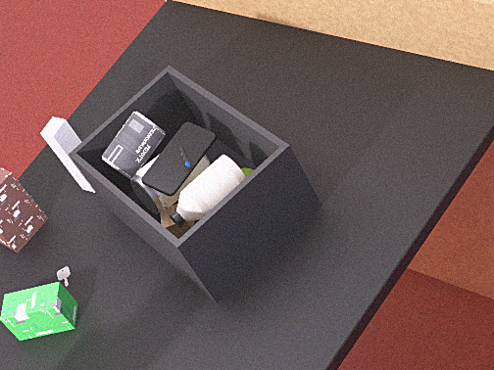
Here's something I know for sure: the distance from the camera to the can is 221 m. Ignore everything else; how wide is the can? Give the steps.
221 m can't be right, so I'll go by the picture.
Depth ≈ 221.3 cm
Edges: (118, 134), (149, 156)
Size in the image = √((149 - 118)² + (156 - 134)²) = 38 px
Focal length ≈ 1190 px
True size = depth × size in the image / focal length = 221.3 × 38 / 1190 = 7.1 cm
